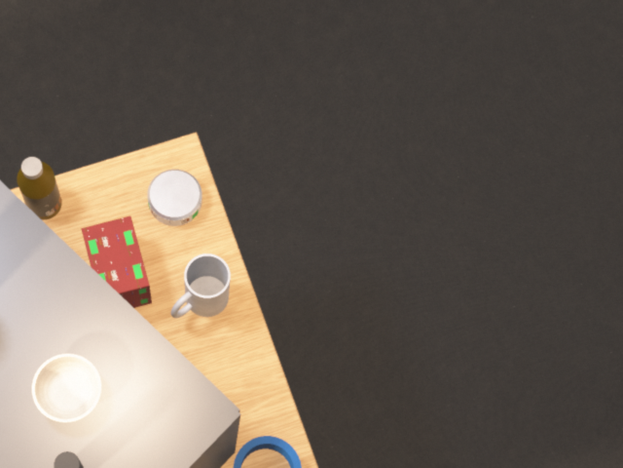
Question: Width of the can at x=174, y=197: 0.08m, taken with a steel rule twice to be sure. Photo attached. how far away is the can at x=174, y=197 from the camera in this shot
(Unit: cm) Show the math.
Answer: True span ≈ 8.0 cm (your figure)
Opposite edges: (147, 197), (201, 197)
Apparent span = 201 − 147 = 54 px
Focal length ≈ 1260 px
Distance = focal length × true span ÷ apparent span = 1260 × 8.0 ÷ 54 = 186.7 cm
